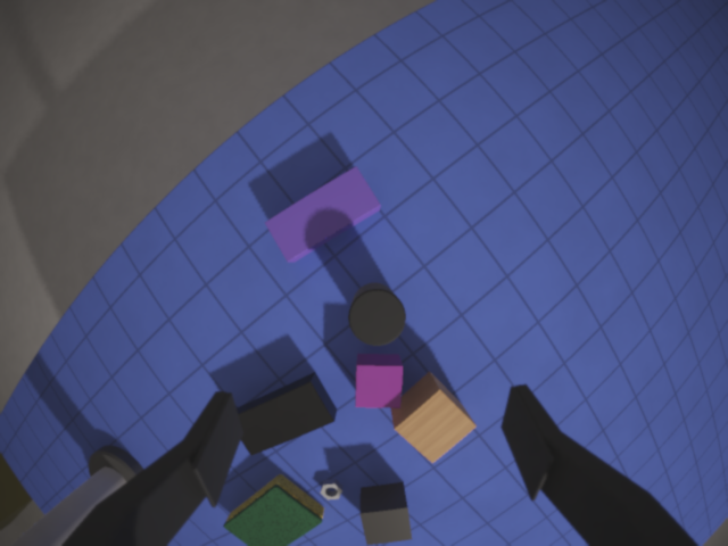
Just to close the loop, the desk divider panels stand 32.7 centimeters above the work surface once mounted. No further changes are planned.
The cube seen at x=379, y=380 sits 27.7 centimeters from the camera.
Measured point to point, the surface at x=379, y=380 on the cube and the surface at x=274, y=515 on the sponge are 18.6 centimeters apart.
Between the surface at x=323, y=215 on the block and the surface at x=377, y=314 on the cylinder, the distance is 9.4 centimeters.
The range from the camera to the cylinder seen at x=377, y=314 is 23.8 centimeters.
